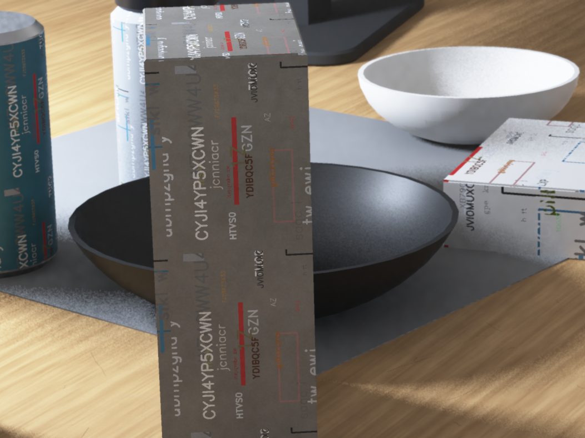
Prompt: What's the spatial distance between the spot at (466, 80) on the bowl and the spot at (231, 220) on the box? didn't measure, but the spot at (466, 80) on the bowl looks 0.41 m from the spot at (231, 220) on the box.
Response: I get 0.564 m.

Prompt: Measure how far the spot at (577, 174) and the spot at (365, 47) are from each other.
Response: The distance is about 0.441 m.

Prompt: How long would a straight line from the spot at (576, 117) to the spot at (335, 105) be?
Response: Around 0.152 m.

